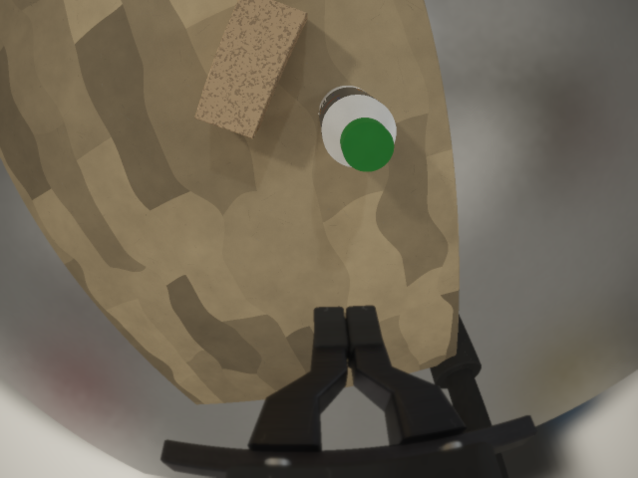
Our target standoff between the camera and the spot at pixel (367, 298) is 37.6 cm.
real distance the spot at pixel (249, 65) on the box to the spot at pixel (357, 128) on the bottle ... 9.9 cm
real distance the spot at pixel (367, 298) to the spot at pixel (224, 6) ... 34.9 cm
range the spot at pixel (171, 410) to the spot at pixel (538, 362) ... 295.5 cm
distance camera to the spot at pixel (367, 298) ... 38.2 cm
